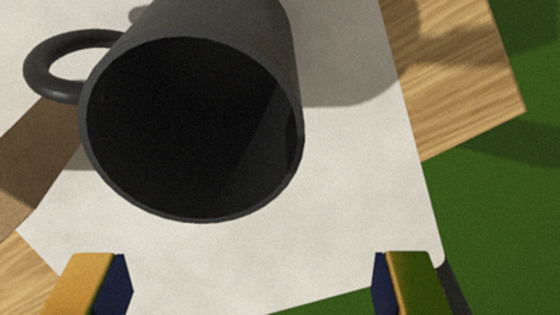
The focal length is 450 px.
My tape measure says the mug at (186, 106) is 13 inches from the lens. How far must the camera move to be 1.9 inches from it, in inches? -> 11.1 inches
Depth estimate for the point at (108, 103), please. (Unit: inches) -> 9.2 inches
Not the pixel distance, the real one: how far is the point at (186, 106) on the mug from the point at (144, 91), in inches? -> 1.7 inches
